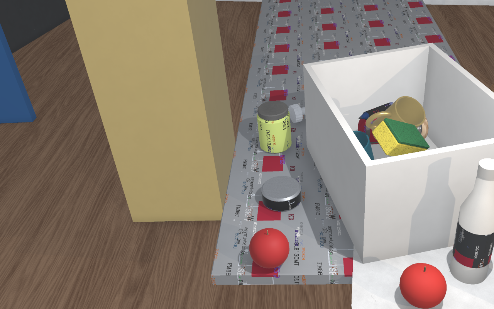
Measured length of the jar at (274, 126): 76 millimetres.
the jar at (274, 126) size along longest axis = 76 millimetres
